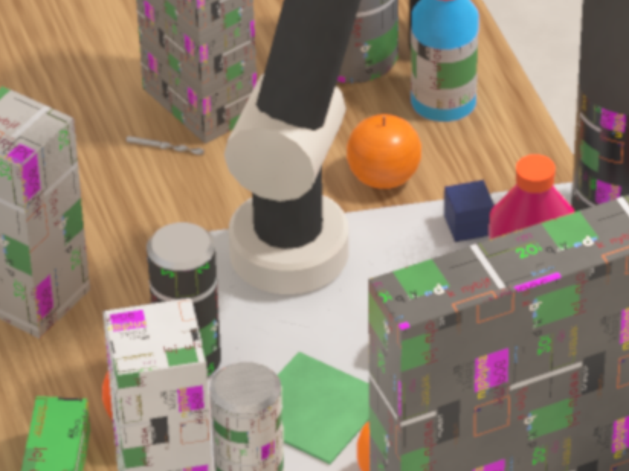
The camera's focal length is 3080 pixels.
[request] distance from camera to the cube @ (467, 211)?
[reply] 2.5 metres
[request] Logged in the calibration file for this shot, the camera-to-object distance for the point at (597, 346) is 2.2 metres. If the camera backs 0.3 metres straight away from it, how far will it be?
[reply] 2.5 metres
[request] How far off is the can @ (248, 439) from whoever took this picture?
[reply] 2.3 metres
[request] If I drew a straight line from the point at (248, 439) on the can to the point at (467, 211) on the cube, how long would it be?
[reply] 0.4 metres
